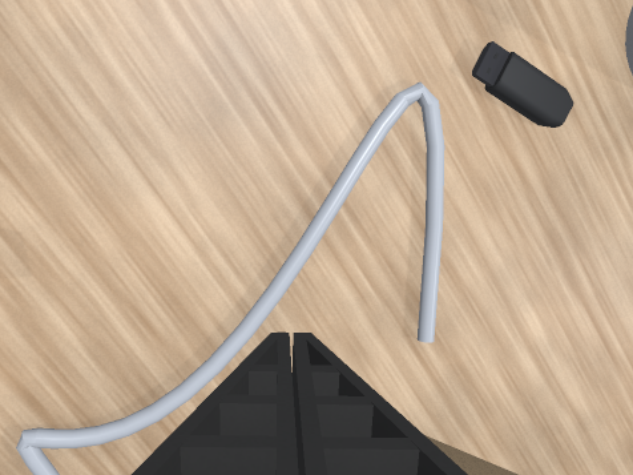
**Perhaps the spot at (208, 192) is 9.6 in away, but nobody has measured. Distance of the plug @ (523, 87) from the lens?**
8.3 in

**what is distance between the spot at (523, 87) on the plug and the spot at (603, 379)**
5.5 in

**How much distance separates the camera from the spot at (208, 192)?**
7.5 in

